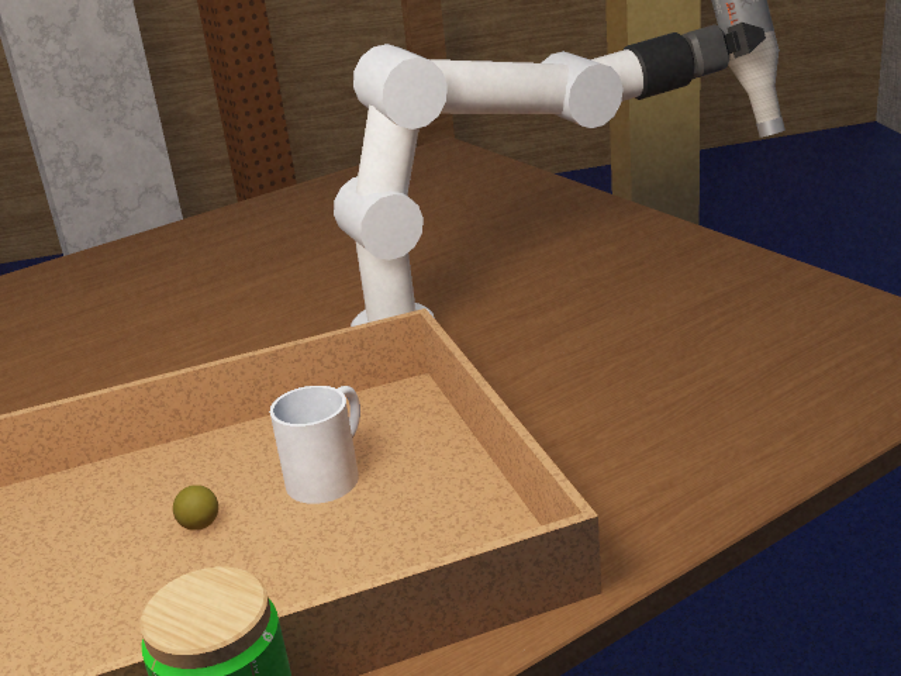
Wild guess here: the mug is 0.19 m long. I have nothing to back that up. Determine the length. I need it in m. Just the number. 0.107
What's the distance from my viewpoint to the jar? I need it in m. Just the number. 0.66
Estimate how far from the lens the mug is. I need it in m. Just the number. 0.966
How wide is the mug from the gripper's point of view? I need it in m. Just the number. 0.066
